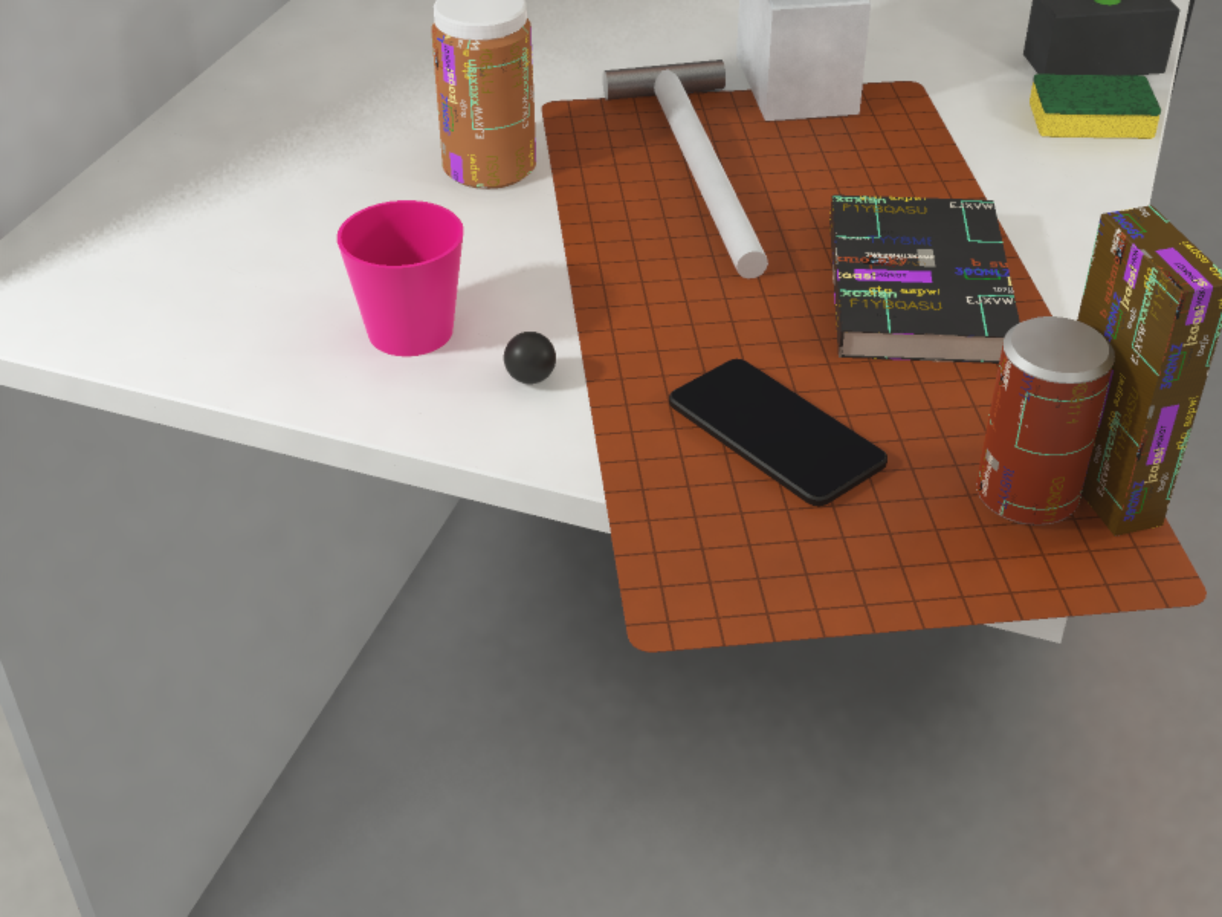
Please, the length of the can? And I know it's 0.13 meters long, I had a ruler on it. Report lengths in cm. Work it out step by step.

Actual size = 13.0 cm (from the question)
No estimate is needed, so the answer is 13.0 cm.
